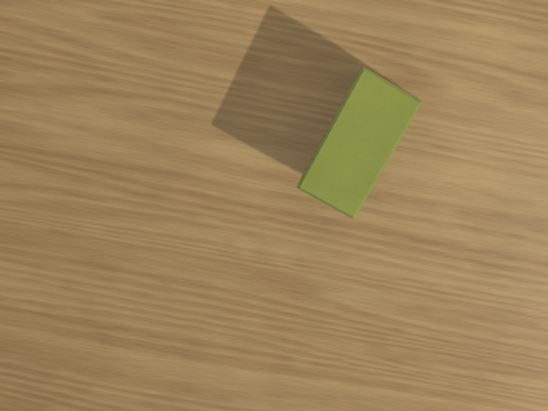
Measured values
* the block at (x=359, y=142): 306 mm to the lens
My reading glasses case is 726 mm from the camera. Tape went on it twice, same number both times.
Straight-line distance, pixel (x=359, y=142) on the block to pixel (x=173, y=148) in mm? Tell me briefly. It comes to 109 mm.
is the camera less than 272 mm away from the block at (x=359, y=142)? nope
